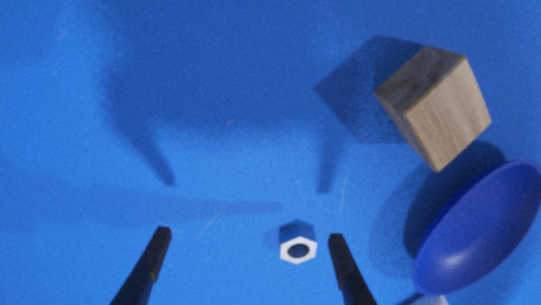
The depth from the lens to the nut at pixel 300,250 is 0.152 meters.
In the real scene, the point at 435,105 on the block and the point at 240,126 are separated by 0.081 meters, point to point.
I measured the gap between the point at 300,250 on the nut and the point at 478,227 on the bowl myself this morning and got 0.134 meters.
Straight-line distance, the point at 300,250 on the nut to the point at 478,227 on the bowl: 0.134 meters.
